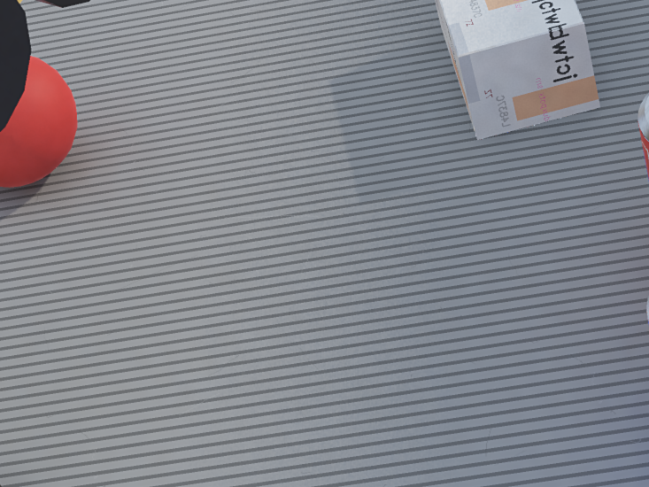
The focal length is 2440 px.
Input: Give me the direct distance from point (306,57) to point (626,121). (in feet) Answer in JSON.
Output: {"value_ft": 0.7}
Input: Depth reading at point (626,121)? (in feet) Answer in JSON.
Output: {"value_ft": 4.6}
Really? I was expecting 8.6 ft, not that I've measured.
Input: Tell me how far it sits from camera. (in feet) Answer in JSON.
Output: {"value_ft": 4.6}
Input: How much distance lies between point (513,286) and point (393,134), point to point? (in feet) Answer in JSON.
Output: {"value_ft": 0.5}
